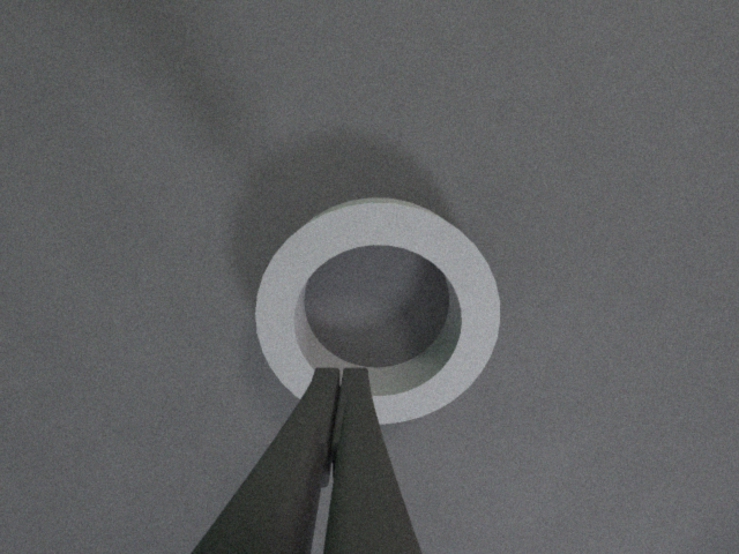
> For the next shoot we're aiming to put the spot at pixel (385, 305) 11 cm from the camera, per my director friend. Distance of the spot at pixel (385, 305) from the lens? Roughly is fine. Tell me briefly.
17 cm from the camera.
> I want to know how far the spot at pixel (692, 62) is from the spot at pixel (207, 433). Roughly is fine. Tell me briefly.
Looks like 30 cm.
